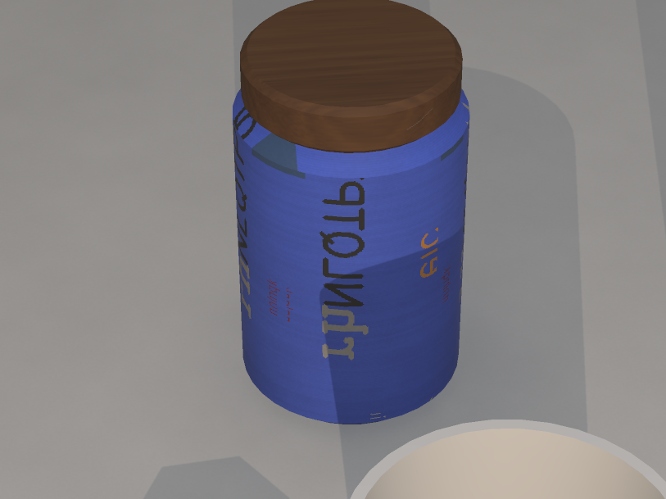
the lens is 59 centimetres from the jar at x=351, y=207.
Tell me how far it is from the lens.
59 centimetres.
